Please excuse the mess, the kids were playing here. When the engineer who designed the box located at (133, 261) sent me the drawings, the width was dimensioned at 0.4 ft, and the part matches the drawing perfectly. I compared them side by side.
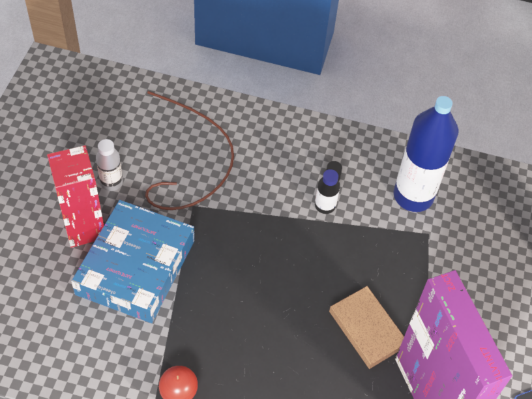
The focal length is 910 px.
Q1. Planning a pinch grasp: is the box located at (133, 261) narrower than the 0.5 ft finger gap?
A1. Yes

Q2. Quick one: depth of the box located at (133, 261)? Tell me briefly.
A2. Depth: 4.1 ft.

